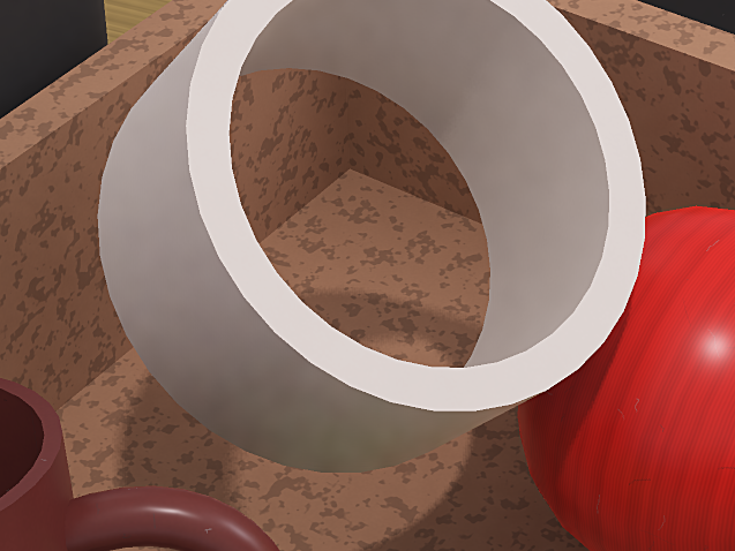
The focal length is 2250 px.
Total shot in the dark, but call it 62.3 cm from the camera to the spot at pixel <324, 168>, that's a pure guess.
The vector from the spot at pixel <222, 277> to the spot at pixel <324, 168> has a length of 19.8 cm.
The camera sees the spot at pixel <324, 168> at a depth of 57.9 cm.
